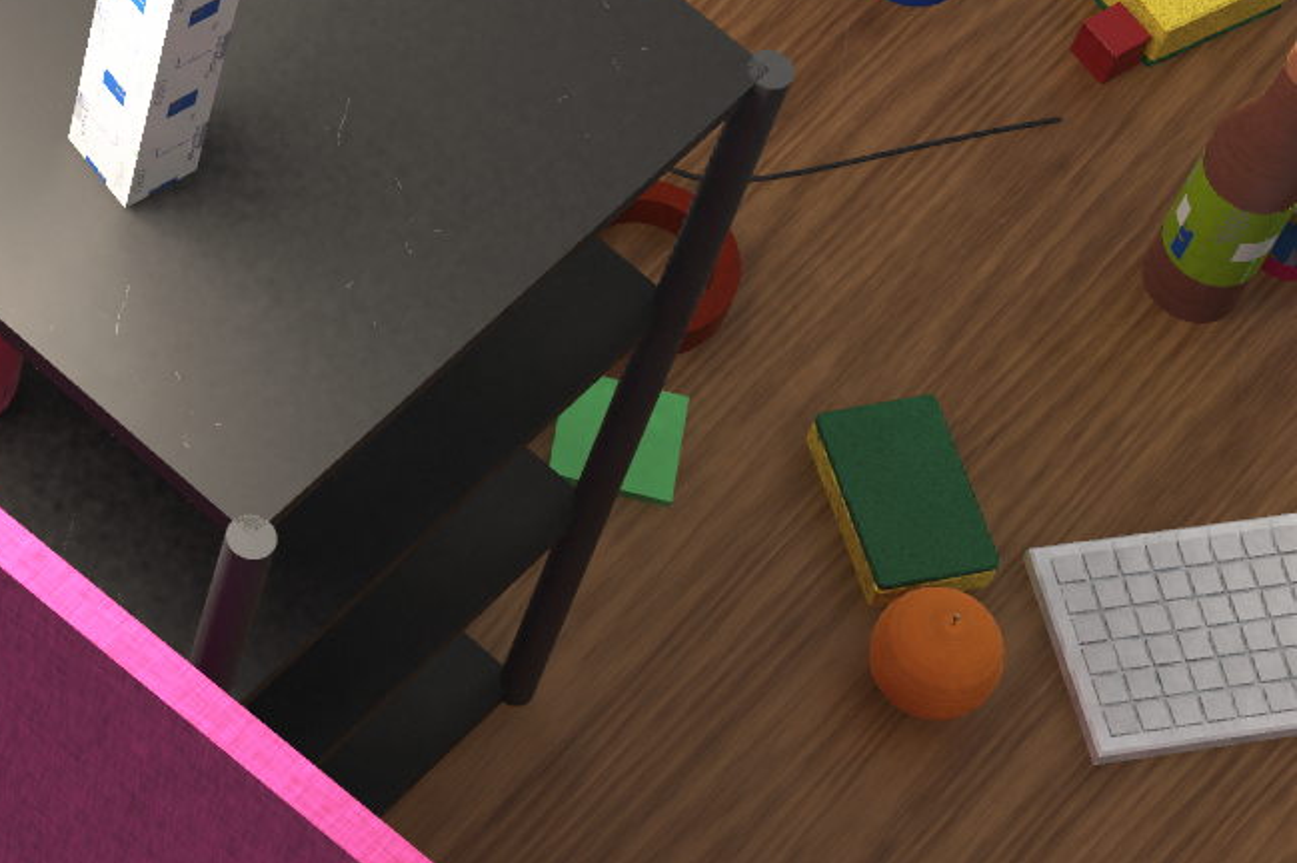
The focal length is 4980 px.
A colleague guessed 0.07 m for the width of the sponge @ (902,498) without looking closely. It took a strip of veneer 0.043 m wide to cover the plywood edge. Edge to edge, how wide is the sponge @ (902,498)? 0.08 m
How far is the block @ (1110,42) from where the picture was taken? 2.92 m
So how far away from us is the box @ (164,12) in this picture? 1.97 m
